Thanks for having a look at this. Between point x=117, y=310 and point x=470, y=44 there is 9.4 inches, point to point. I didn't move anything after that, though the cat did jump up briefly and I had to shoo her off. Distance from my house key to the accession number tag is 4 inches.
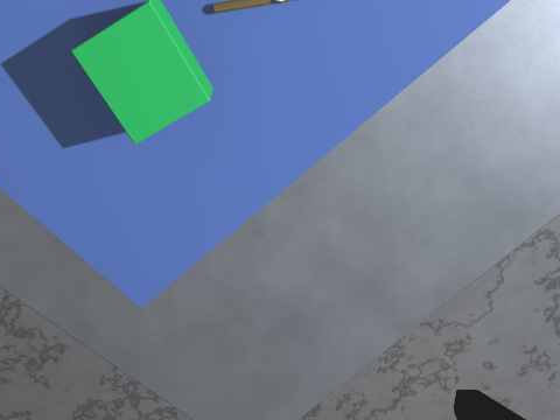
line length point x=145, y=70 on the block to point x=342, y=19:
3.8 inches
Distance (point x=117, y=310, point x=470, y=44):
9.4 inches
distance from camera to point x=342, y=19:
10.1 inches
